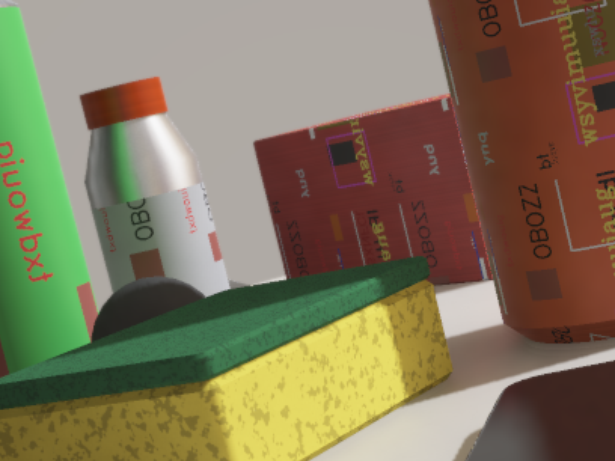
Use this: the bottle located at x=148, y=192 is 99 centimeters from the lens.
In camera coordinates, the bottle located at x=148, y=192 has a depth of 99 centimeters.
